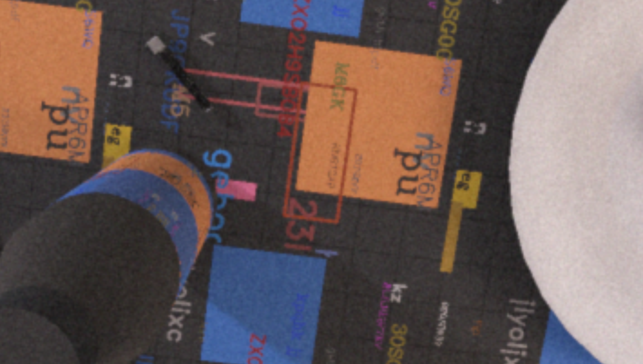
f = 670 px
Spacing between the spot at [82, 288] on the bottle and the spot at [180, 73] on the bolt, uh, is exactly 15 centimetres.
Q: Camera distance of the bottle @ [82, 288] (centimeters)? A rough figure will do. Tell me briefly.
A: Depth: 18 centimetres.
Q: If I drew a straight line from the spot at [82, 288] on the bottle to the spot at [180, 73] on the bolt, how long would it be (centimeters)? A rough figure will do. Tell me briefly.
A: No need to estimate: it's 15 centimetres.
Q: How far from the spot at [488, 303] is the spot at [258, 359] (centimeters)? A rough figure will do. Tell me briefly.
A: I get 12 centimetres.
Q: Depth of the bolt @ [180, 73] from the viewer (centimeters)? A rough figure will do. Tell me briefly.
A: It's 31 centimetres away.
